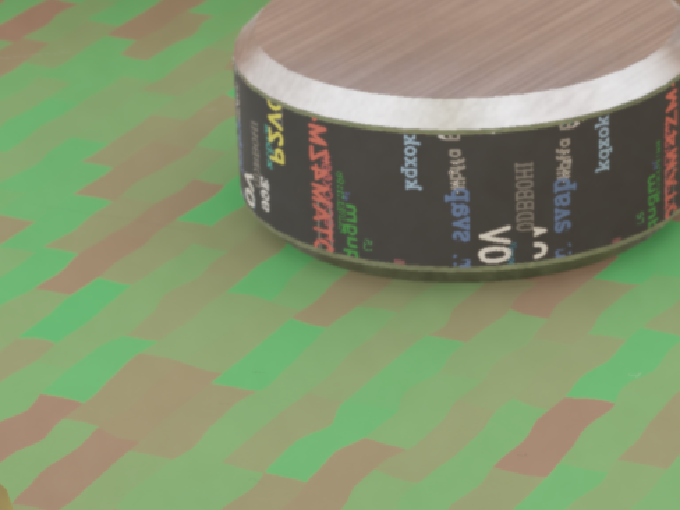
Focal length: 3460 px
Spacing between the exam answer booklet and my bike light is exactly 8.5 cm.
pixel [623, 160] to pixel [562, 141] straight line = 1.4 cm
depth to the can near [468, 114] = 59.5 cm
